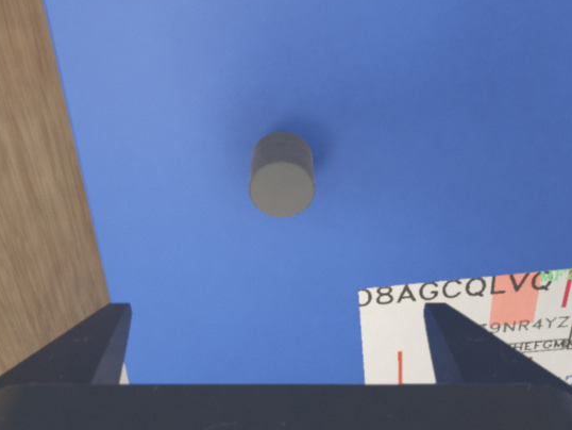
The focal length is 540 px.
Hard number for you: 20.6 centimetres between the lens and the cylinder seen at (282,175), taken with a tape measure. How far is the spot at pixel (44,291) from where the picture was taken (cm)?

The camera is 63.5 centimetres from the spot at pixel (44,291).

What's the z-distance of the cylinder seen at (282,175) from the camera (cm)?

The answer is 20.6 centimetres.

